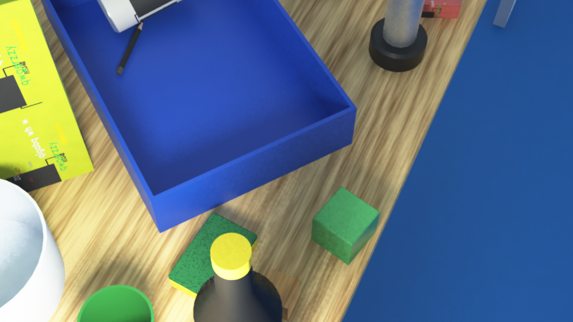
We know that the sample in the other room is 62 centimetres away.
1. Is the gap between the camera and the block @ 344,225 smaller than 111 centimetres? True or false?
True
